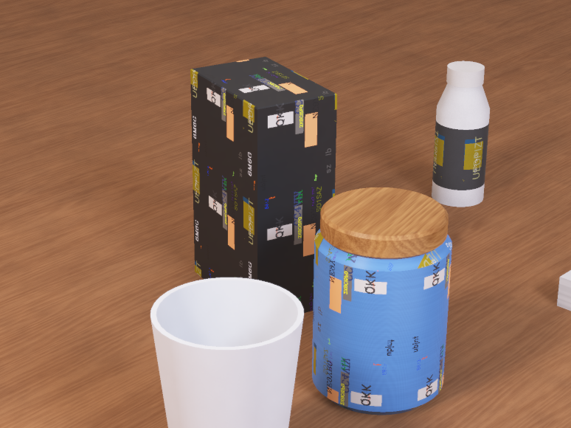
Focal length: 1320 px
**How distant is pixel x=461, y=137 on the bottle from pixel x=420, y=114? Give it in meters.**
0.236m

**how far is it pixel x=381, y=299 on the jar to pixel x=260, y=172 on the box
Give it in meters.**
0.142m

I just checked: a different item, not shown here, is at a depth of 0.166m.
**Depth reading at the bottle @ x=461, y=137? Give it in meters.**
1.076m

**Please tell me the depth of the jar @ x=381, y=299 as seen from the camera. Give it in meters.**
0.77m

